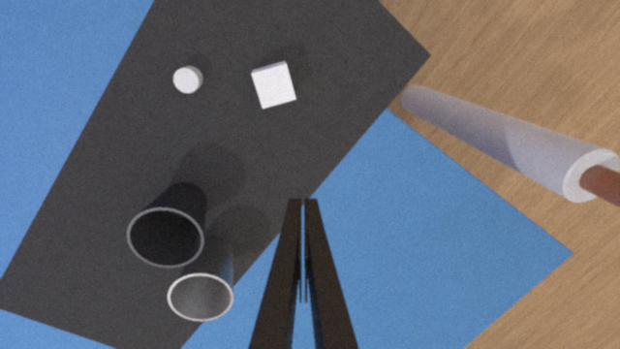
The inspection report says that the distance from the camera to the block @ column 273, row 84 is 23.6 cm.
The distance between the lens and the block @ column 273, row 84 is 23.6 cm.
